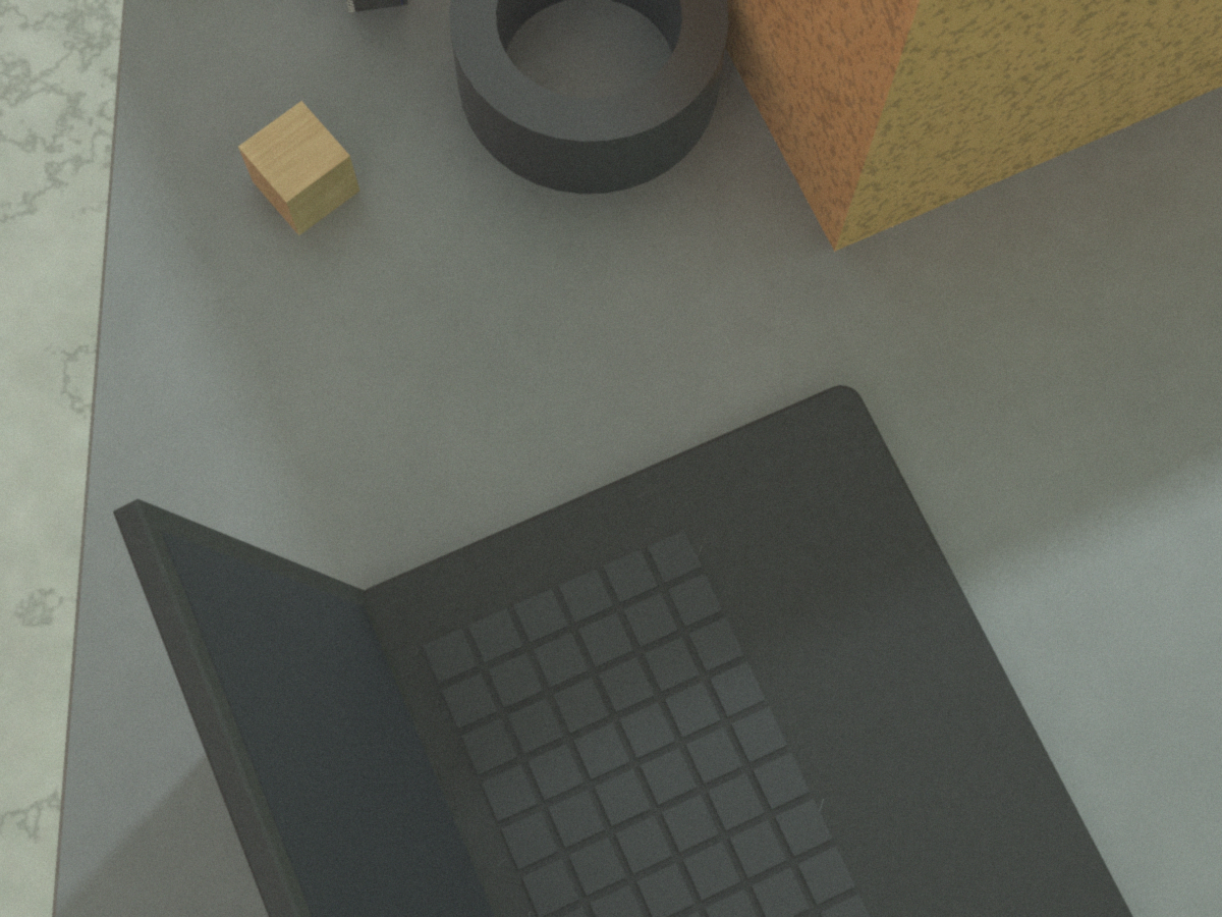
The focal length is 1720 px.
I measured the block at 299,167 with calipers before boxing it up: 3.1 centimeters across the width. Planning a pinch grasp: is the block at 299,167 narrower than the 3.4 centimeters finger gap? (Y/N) Y
